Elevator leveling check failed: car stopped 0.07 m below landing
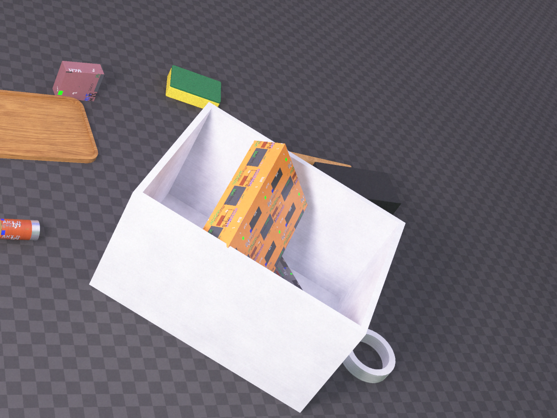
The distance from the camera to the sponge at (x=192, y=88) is 1.87 m.
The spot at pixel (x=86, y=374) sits 1.31 m from the camera.
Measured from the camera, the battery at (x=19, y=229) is 1.41 m away.
